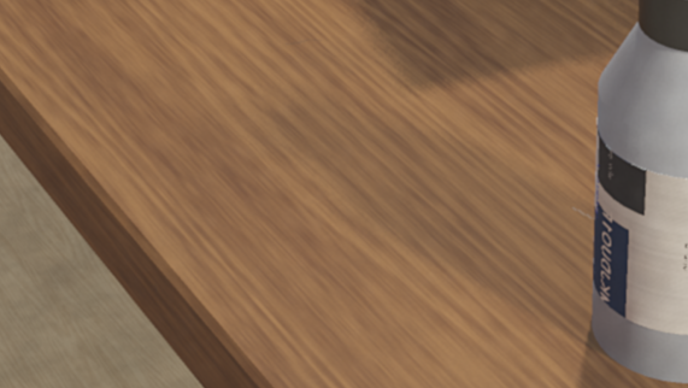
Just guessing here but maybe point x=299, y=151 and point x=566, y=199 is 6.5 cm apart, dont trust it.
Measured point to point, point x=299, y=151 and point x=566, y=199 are 8.1 cm apart.
